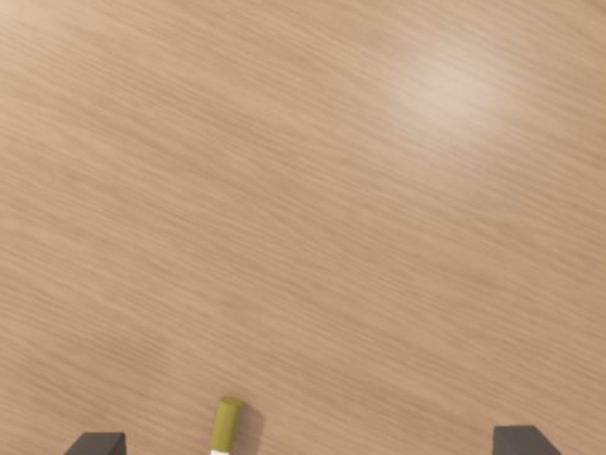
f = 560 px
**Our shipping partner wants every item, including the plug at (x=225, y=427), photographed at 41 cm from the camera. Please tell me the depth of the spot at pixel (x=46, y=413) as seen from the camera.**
Depth: 42.7 cm.

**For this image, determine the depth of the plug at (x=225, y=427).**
That's 40.7 cm.

